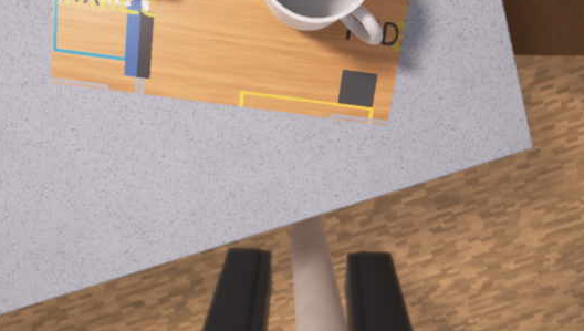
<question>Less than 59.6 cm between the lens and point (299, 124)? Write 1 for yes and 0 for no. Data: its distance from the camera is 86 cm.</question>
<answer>0</answer>
